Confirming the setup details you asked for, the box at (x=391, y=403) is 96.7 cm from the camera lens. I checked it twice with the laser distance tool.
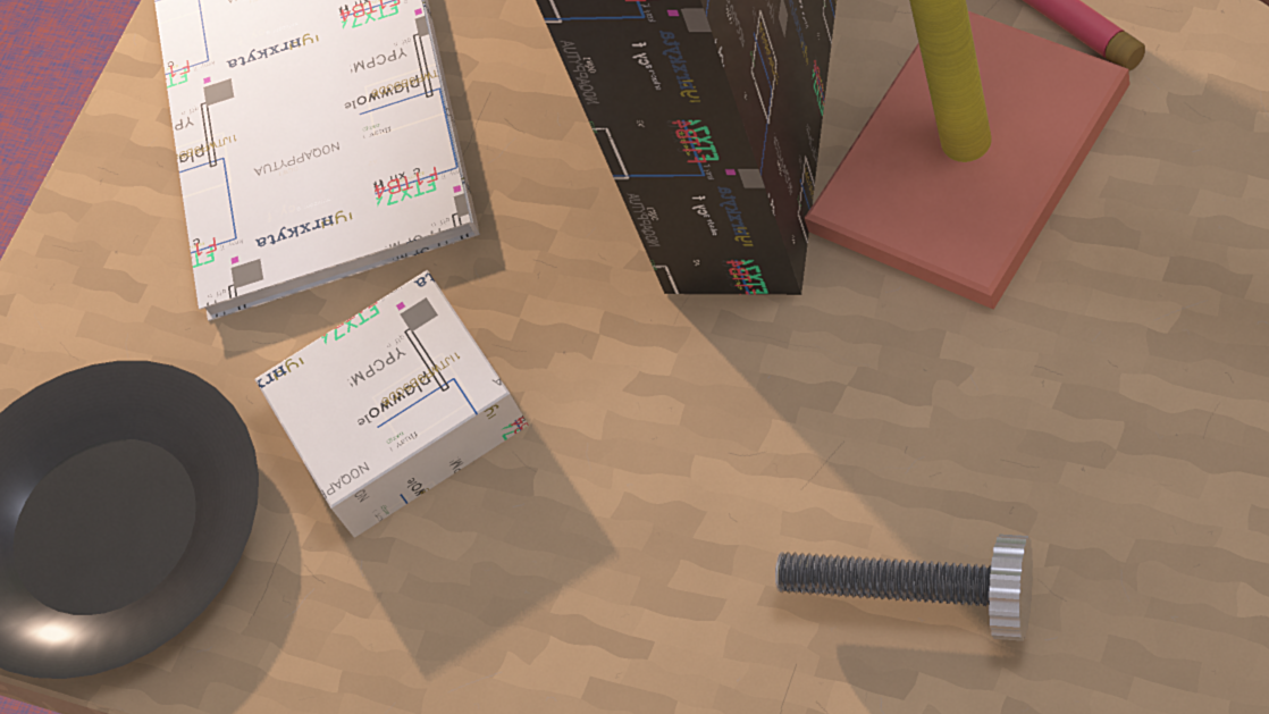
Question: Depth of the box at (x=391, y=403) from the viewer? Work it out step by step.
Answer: Distance from the camera ≈ 96.7 cm (your figure)
So the depth is 96.7 cm.
